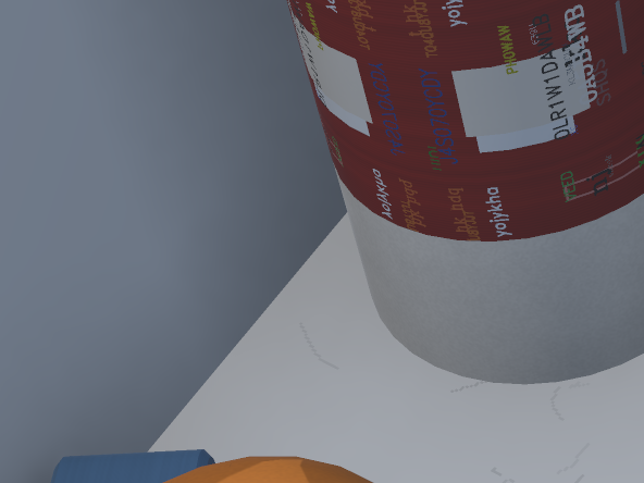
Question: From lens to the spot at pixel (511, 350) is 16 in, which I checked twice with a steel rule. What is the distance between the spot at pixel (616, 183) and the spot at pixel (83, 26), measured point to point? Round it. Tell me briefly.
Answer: 4 in

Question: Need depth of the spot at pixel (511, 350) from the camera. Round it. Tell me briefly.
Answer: I'll go with the given 16 in.

